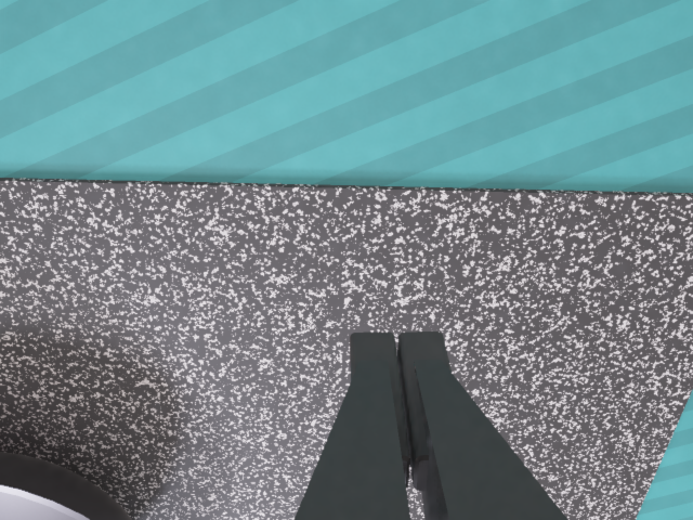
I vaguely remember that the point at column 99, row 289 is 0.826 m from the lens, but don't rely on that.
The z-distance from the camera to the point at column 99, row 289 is 0.175 m.
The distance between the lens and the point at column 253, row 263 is 0.17 m.
